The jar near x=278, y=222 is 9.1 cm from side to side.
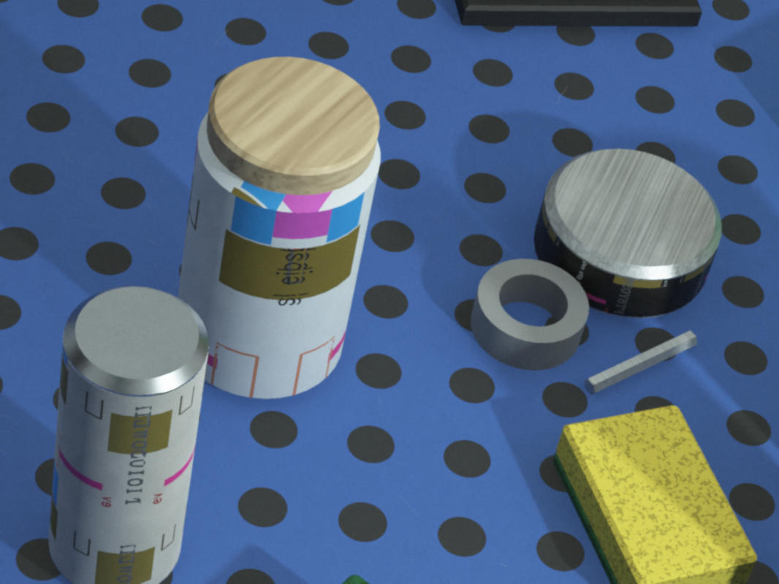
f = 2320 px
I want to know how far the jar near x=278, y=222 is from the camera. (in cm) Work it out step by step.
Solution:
Real span: about 9.1 cm, as given
Opposite edges: (189, 210), (362, 245)
Apparent span = sqrt((362 - 189)^2 + (245 - 210)^2) = 177 px
Distance = focal length * real span / apparent span = 2320 * 9.1 / 177 = 119.3 cm
